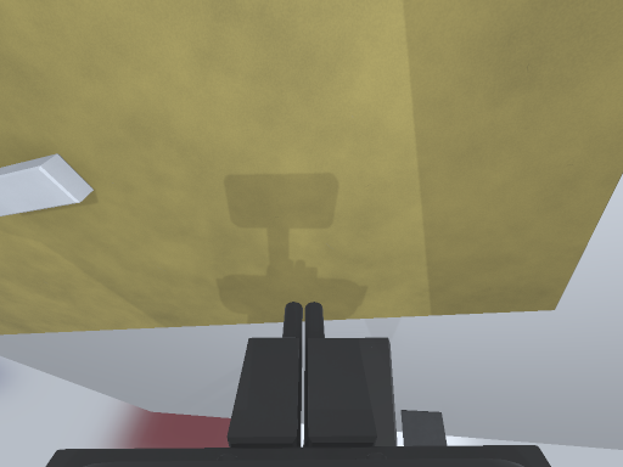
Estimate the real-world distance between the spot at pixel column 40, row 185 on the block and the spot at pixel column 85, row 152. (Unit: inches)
1.4 inches

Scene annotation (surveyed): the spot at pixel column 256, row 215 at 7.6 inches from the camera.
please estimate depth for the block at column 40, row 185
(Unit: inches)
6.8 inches

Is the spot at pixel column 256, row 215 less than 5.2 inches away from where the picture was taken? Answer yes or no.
No

